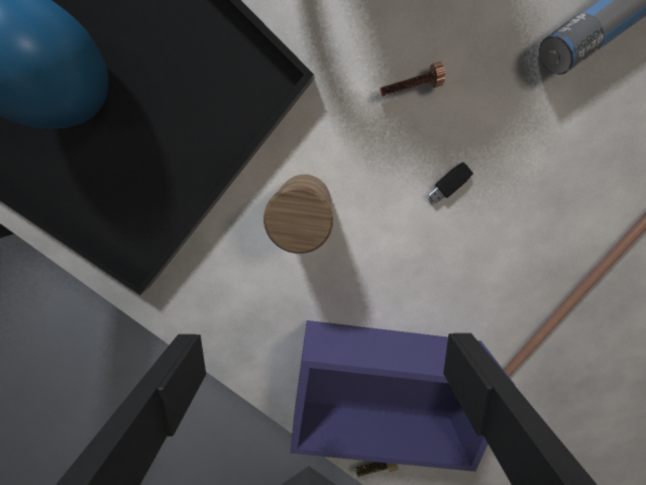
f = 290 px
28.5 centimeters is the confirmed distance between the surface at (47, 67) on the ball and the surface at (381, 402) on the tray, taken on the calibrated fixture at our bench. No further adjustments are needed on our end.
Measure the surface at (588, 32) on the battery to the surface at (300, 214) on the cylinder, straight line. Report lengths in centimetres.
About 16.2 centimeters.

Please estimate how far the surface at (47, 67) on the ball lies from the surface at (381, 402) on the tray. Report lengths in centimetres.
28.5 centimeters.

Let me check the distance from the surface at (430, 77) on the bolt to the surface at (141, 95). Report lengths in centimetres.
About 16 centimeters.

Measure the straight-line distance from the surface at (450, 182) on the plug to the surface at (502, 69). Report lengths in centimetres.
About 6.5 centimeters.

